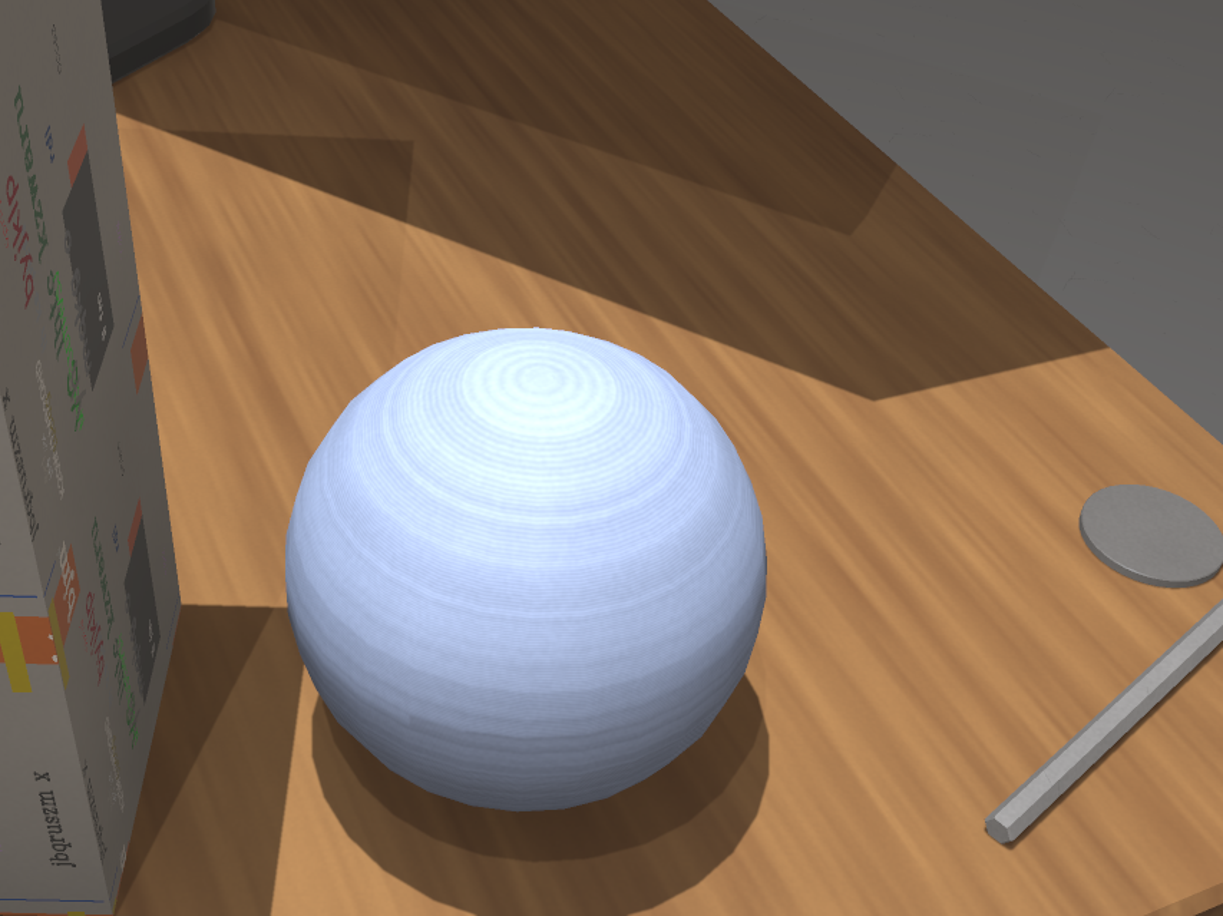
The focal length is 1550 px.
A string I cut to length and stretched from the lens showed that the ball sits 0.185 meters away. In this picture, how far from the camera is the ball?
0.185 meters.
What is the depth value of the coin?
About 0.278 meters.
